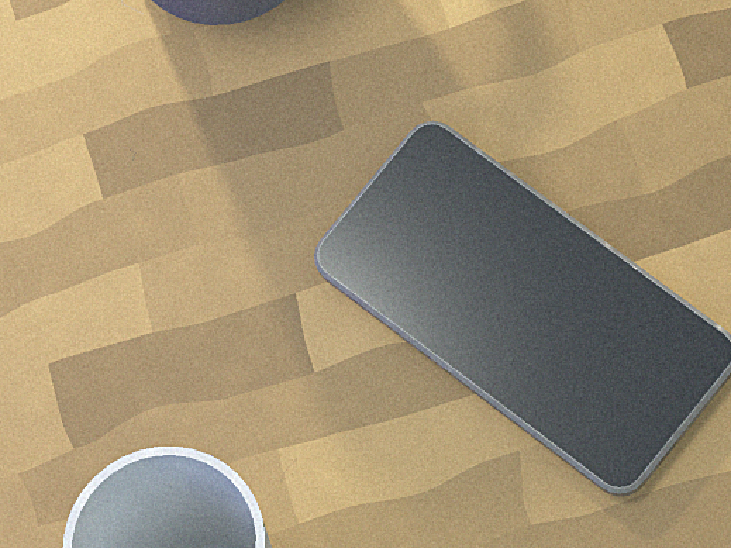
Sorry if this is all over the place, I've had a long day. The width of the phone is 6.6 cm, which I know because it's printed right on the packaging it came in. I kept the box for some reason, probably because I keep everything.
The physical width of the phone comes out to 6.6 cm.
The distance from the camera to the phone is 104 cm.
